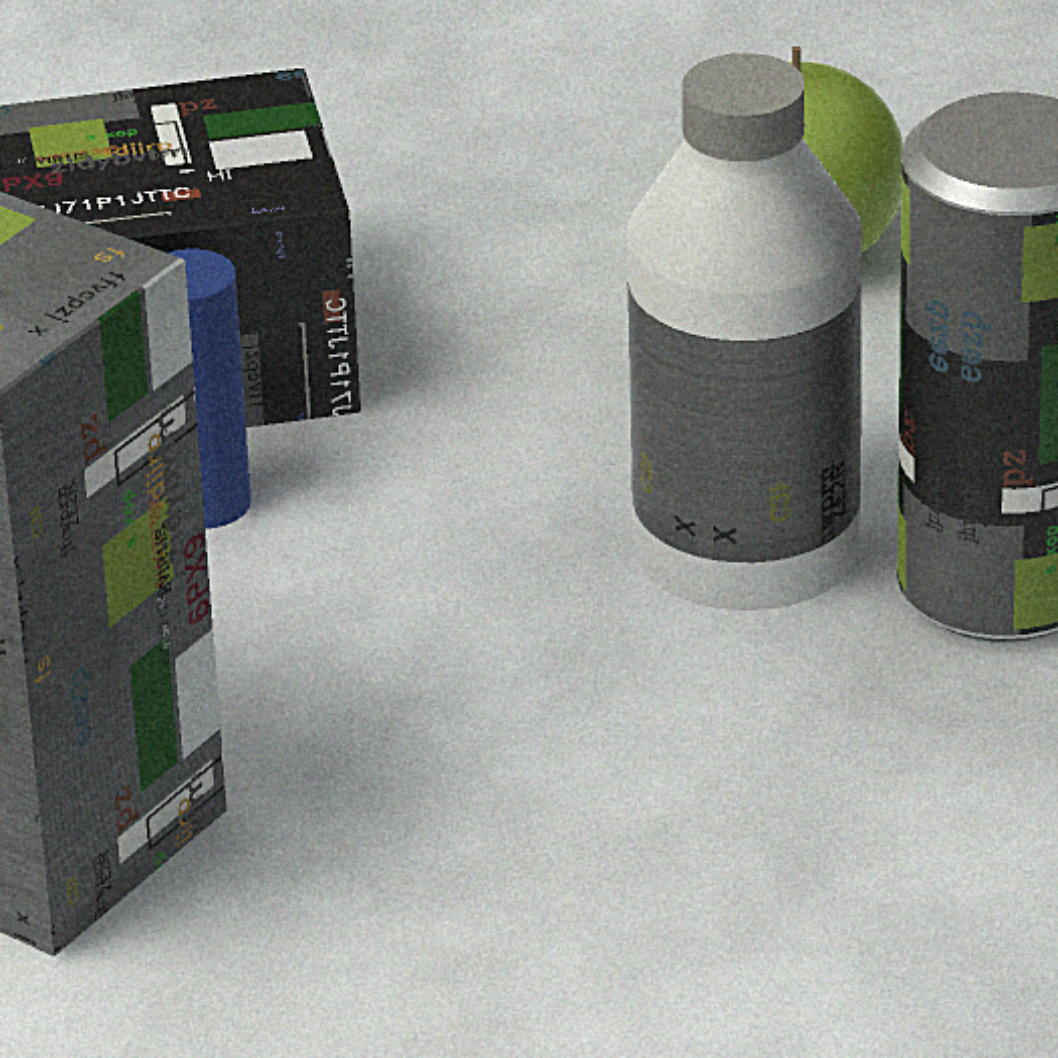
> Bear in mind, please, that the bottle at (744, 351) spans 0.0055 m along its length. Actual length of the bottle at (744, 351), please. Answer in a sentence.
Roughly 0.15 m. The 0.0055 m figure must have the wrong number or unit.
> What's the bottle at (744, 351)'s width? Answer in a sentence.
I'd estimate 0.06 m.
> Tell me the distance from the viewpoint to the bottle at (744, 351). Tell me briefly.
Close to 1.34 m.
